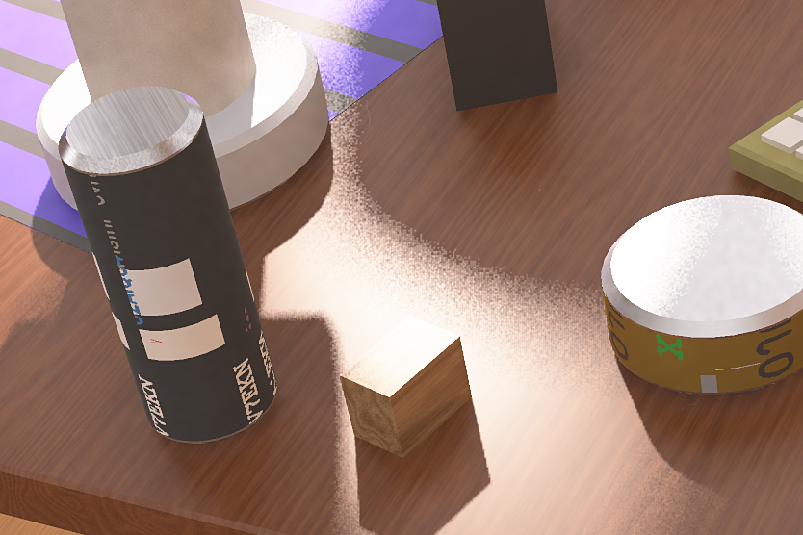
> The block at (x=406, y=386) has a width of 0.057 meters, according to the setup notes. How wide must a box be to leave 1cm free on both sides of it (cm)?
7.7cm
